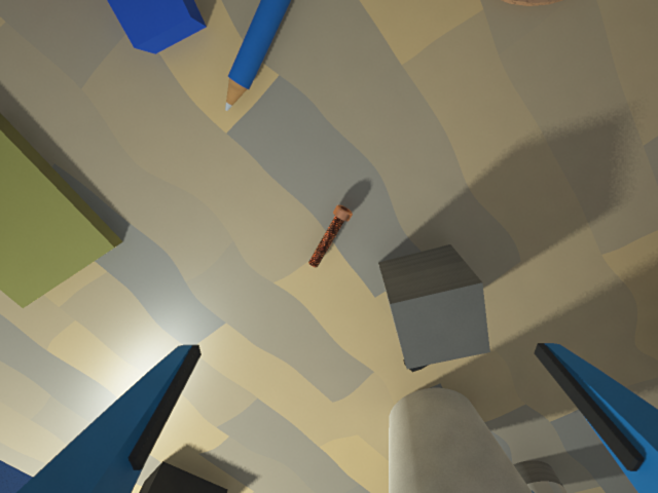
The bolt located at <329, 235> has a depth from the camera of 16 cm.
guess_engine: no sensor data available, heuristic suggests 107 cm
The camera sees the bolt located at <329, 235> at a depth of 16 cm.
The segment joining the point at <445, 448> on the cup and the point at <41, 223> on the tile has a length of 25 cm.
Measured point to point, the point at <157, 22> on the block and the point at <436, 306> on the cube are 16 cm apart.
